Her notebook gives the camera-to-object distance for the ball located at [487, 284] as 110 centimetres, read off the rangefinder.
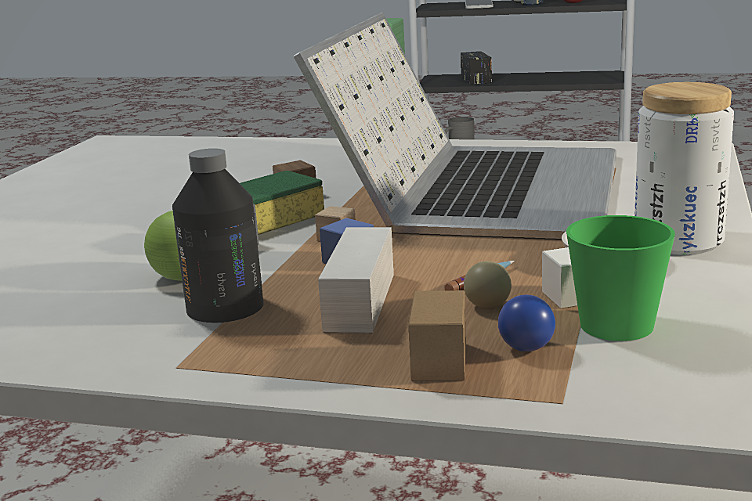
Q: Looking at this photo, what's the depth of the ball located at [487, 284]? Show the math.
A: Distance: about 110.0 cm (given)
No estimate is needed, so the answer is 110.0 cm.
